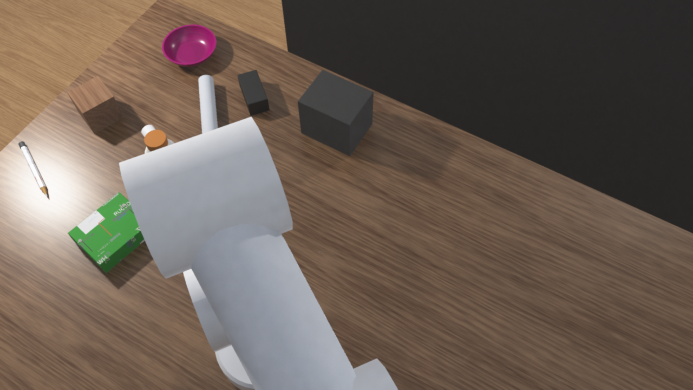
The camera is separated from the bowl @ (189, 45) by 113.4 centimetres.
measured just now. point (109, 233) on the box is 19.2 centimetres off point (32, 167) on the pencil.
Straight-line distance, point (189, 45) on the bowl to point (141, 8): 109.3 centimetres.
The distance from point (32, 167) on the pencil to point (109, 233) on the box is 19.2 centimetres.
